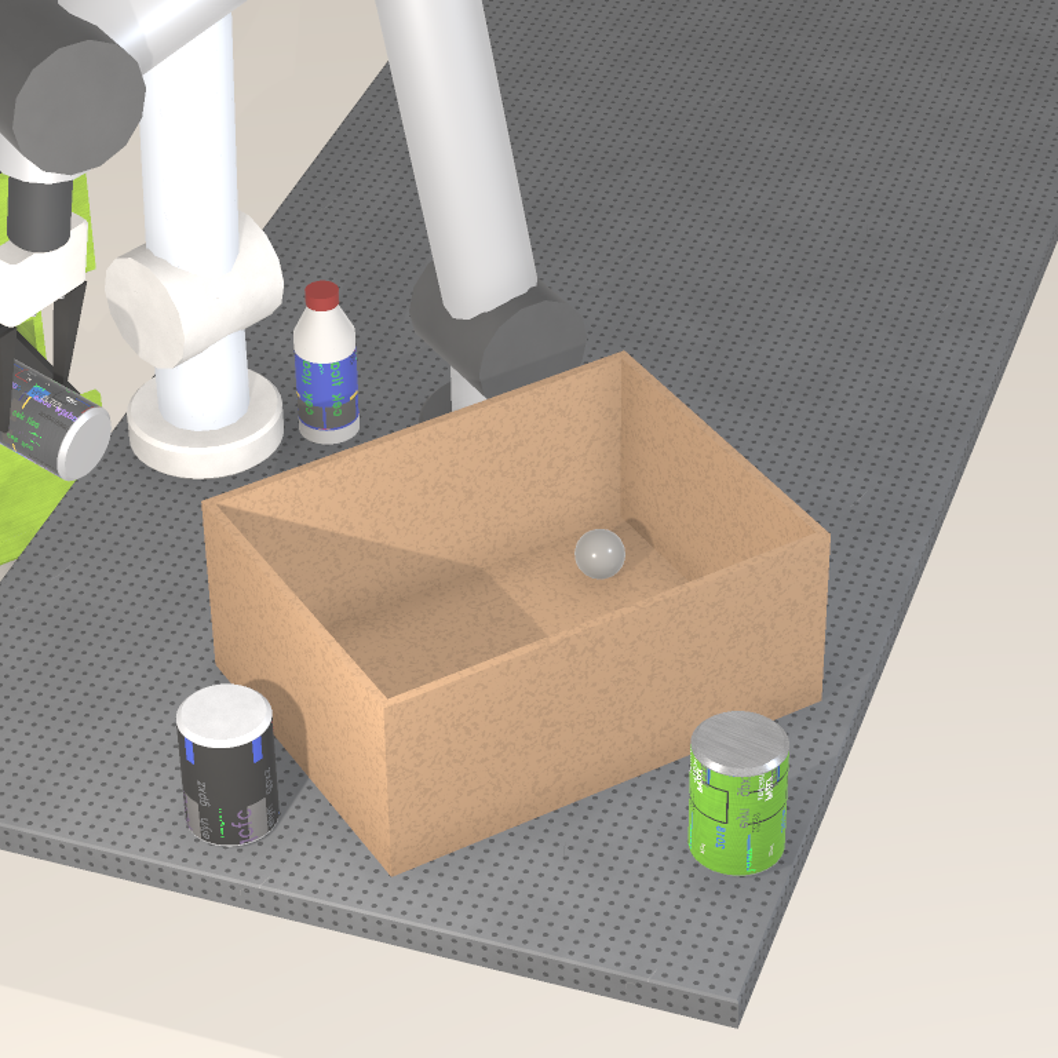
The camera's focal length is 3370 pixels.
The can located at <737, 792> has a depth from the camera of 2.52 m.
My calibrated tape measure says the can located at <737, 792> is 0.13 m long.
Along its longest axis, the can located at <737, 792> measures 0.13 m.
